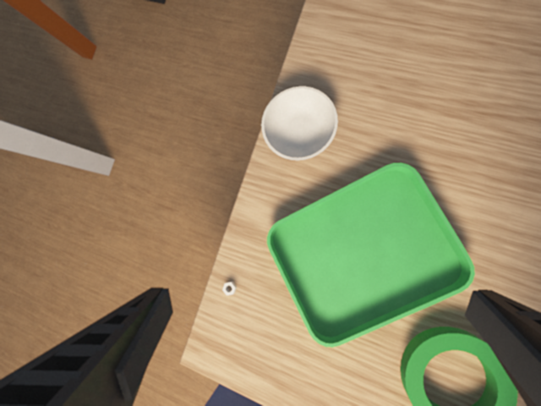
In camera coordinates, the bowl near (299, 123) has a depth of 0.396m.
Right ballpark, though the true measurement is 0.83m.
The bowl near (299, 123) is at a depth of 0.83m.
